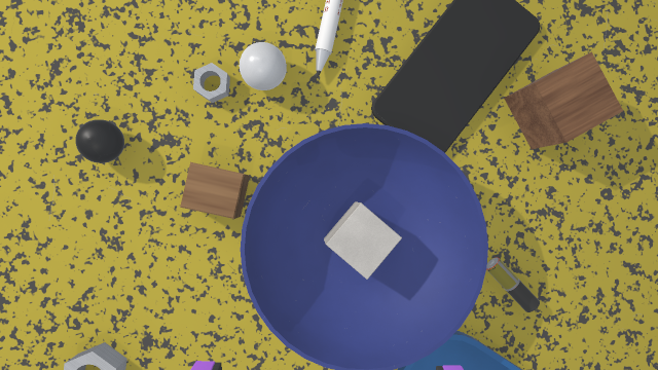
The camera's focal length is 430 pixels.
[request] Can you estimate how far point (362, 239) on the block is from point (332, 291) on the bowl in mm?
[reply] 63 millimetres
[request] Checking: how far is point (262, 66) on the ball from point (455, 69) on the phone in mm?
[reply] 160 millimetres
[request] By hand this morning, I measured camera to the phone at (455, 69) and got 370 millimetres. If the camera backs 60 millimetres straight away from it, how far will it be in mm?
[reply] 430 millimetres
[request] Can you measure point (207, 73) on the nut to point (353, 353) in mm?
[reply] 254 millimetres
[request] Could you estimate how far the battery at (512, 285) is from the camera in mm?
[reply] 363 millimetres
